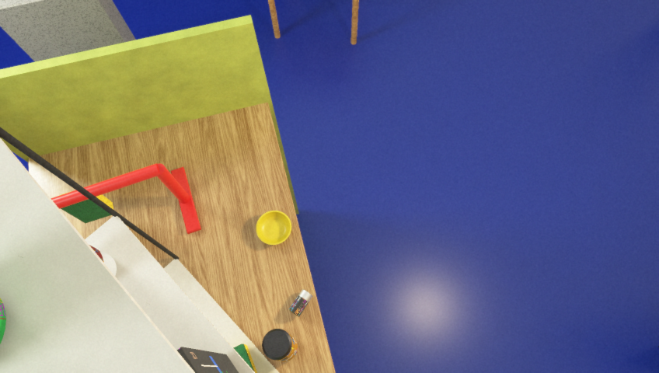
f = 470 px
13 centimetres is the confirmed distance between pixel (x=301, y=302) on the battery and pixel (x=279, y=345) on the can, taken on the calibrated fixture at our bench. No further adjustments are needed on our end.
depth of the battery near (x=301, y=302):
87 centimetres.
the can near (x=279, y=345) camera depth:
75 centimetres.
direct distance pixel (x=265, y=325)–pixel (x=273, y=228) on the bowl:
19 centimetres.
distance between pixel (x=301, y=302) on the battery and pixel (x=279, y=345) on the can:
13 centimetres.
